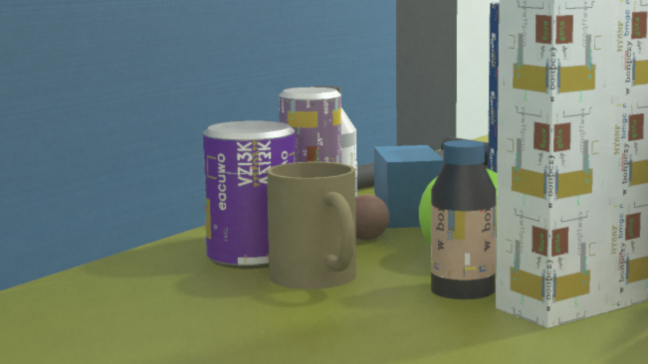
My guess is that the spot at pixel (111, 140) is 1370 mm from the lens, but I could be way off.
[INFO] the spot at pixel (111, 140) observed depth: 1229 mm
